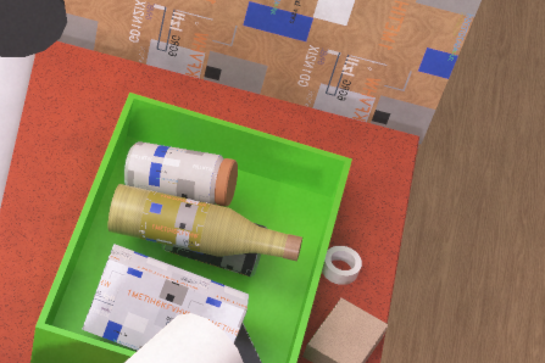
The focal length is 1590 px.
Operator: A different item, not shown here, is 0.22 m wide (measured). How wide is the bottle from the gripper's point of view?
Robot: Around 0.06 m
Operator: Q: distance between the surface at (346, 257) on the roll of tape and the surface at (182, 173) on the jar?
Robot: Around 0.25 m
